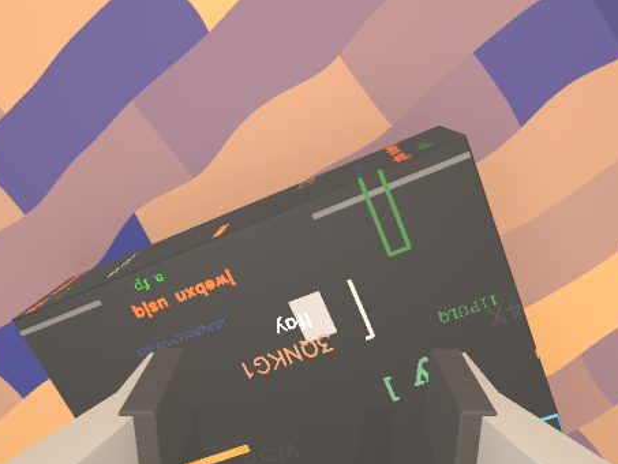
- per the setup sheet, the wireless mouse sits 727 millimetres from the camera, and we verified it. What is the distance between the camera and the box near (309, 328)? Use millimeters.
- 174 millimetres.
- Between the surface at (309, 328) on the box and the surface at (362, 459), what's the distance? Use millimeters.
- 60 millimetres.
